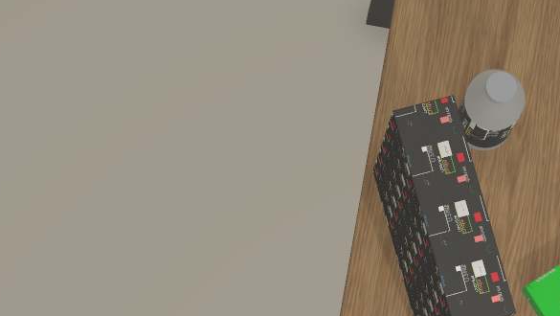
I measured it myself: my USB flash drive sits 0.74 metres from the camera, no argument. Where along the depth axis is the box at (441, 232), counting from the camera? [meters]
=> 2.48 metres.
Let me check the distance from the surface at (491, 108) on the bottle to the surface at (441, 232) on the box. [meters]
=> 0.22 metres.
